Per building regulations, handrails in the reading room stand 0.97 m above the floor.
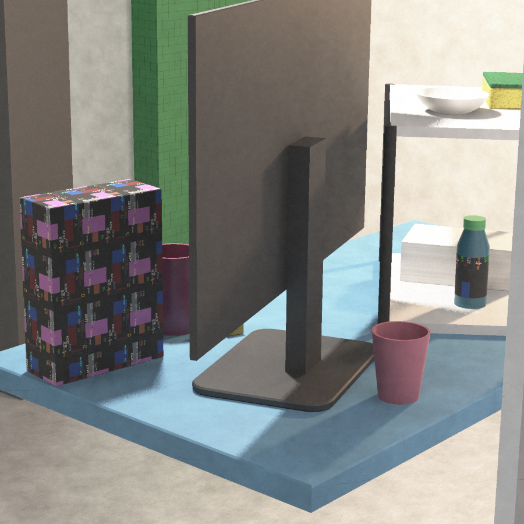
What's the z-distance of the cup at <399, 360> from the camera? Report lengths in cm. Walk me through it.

Physical size ≈ 9.7 cm
Edge pixels: (401, 321), (401, 404)
Size in the image = 404 - 321 = 83 px
Focal length ≈ 1370 px
Depth = focal length * physical size / size in the image = 1370 * 9.7 / 83 = 160.1 cm
